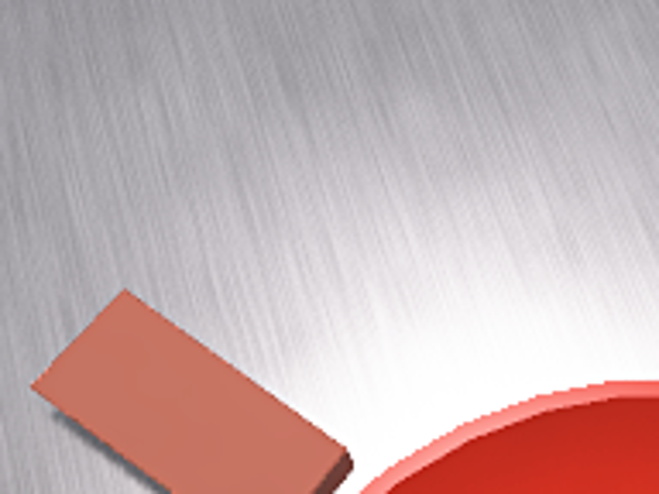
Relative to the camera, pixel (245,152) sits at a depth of 24 centimetres.
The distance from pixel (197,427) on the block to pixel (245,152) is 7 centimetres.
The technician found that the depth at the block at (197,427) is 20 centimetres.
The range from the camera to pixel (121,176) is 24 centimetres.
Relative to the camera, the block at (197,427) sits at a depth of 20 centimetres.
